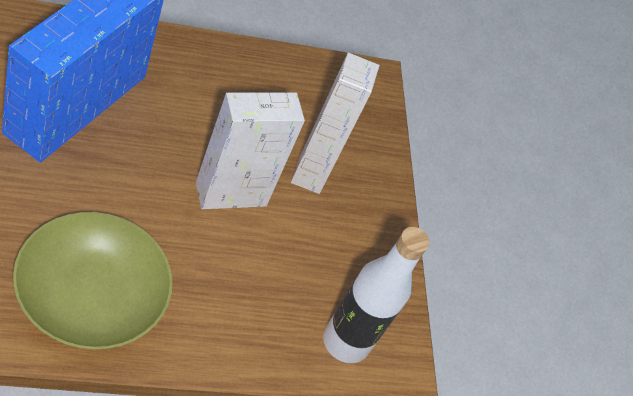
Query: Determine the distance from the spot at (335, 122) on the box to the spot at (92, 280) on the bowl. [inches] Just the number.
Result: 13.2
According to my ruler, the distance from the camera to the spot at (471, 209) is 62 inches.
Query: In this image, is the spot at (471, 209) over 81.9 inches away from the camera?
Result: No
